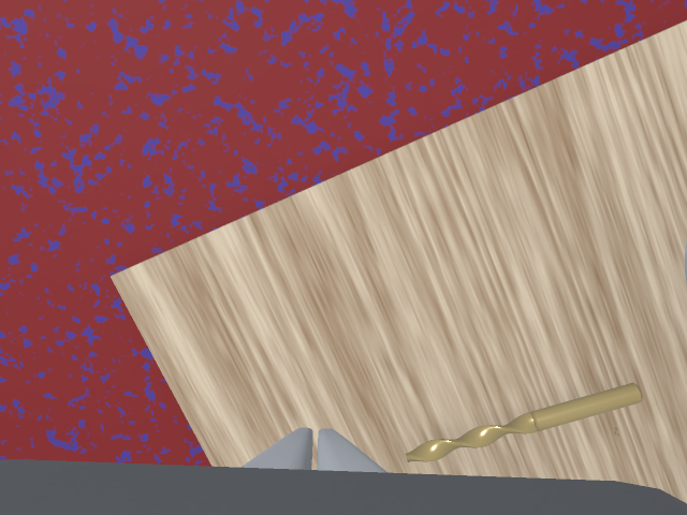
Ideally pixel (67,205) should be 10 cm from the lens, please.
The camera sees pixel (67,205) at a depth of 14.8 cm.
